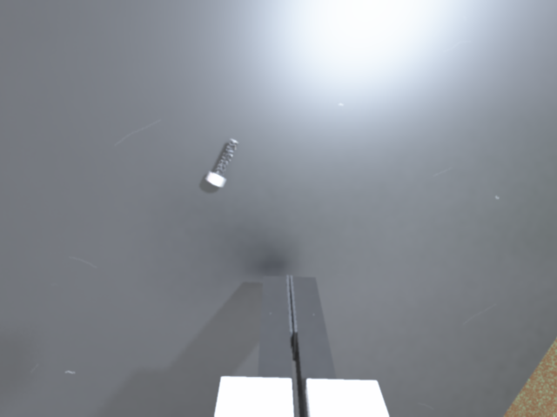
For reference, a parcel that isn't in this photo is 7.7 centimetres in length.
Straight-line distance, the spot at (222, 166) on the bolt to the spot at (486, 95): 15.1 centimetres.
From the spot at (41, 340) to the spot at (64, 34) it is 15 centimetres.
